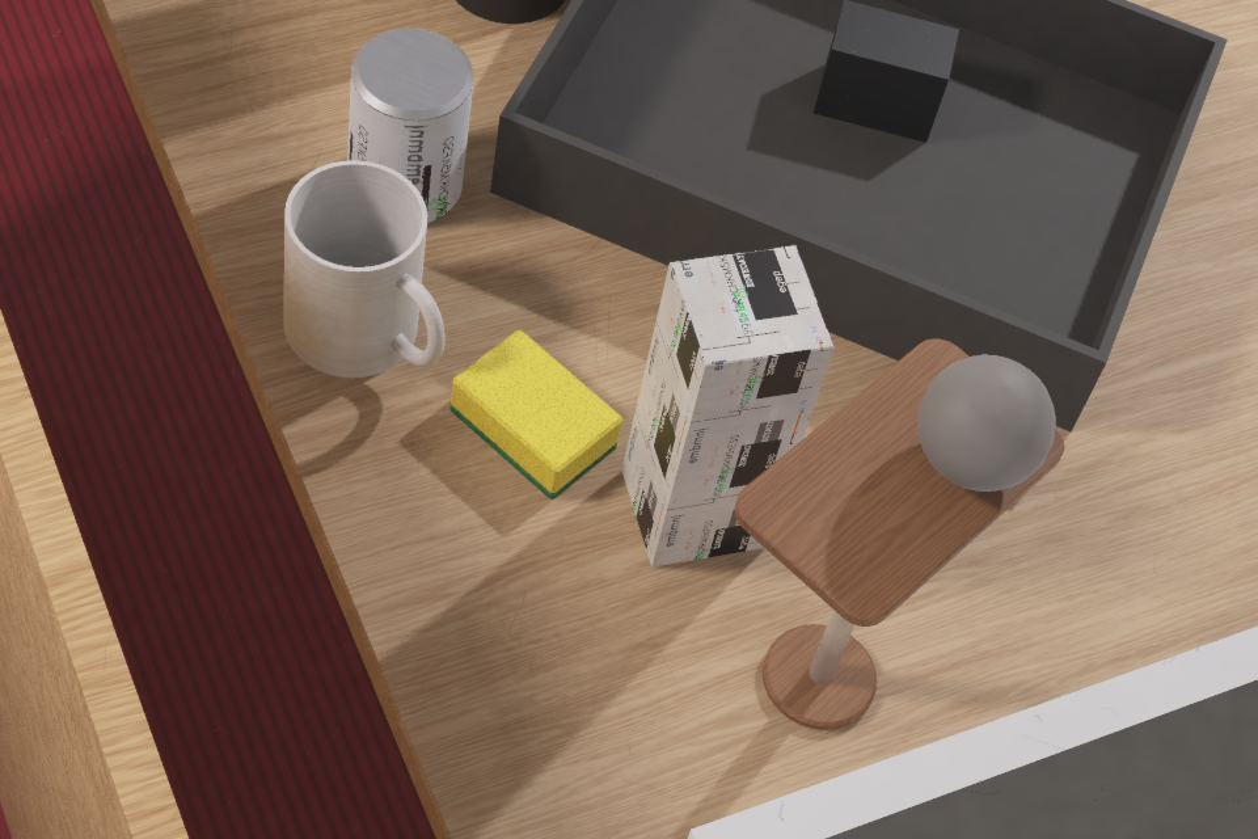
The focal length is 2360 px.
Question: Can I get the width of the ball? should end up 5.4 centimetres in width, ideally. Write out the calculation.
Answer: Depth ≈ 113.5 cm
Edge pixels: (917, 423), (1054, 423)
Size in pixels = 1054 − 917 = 137 px
True size = depth × size in pixels ÷ focal length = 113.5 × 137 ÷ 2360 = 6.6 cm
